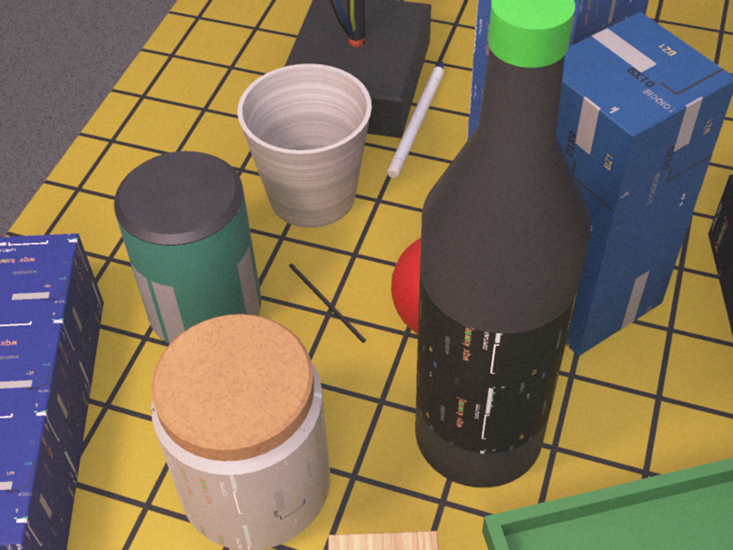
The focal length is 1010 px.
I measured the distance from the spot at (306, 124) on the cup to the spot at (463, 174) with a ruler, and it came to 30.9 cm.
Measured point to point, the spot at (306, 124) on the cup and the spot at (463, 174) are 30.9 cm apart.
